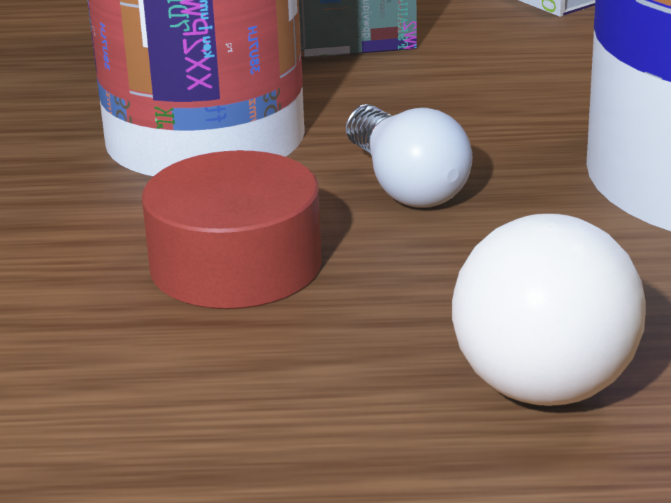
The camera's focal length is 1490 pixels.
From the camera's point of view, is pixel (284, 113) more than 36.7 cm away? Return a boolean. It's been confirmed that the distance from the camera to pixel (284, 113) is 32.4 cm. false
